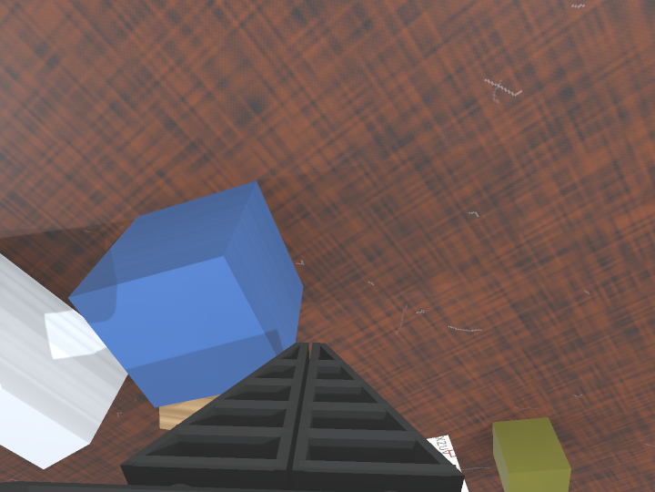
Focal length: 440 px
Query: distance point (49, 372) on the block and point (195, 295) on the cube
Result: around 3.9 inches
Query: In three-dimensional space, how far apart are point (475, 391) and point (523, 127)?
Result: around 5.3 inches
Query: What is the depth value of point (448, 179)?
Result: around 6.5 inches
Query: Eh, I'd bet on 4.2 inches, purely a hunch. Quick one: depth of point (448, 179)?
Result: around 6.5 inches
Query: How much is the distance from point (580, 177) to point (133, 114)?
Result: around 6.4 inches
